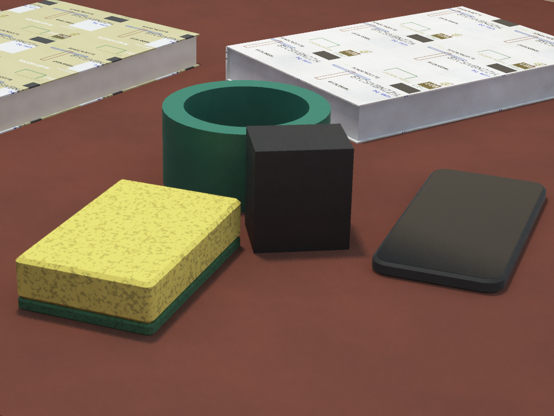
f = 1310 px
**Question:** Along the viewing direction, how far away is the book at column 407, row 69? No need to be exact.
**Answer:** Roughly 94cm.

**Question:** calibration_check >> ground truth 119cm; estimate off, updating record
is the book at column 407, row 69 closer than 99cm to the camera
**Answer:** nope

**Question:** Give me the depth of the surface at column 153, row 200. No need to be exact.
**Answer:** That's 89cm.

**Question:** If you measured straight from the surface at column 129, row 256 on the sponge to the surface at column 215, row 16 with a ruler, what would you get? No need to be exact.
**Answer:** Straight line: 71cm.

